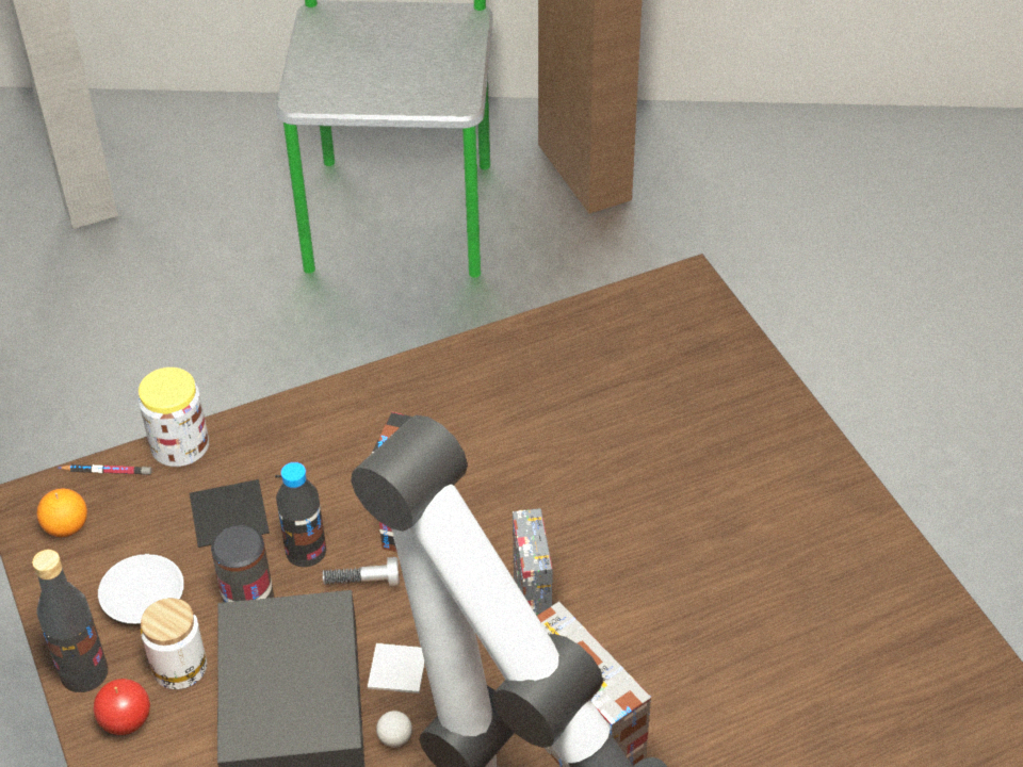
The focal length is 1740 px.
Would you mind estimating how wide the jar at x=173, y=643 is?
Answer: roughly 7 centimetres
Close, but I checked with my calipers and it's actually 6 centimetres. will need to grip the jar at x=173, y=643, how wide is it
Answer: 6 centimetres
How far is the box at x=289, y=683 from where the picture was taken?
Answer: roughly 188 centimetres
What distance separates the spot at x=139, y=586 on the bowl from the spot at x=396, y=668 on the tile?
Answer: roughly 33 centimetres
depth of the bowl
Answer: roughly 204 centimetres
